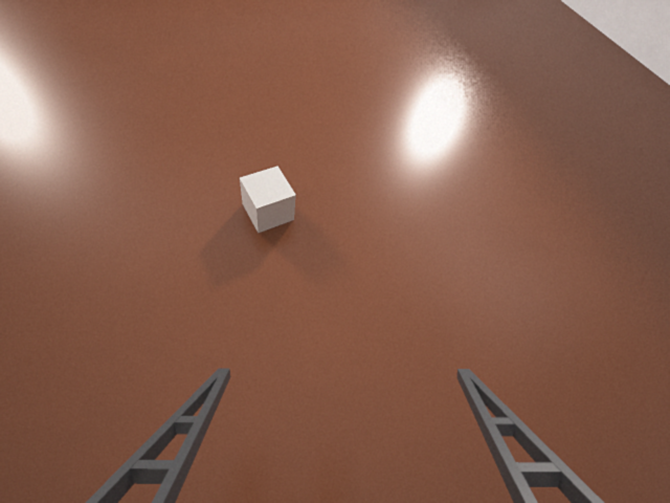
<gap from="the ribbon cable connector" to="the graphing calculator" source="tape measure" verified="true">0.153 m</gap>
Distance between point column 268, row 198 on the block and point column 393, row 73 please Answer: 0.344 m
